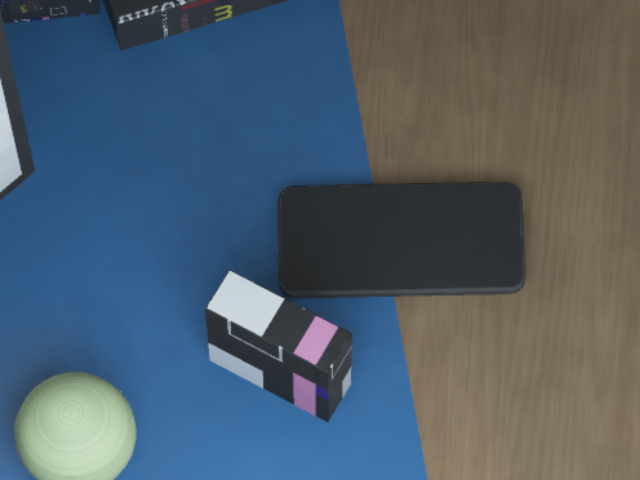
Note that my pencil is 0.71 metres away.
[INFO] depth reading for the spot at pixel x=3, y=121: 1.59 metres.
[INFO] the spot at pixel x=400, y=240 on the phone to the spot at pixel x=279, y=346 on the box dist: 0.14 metres.
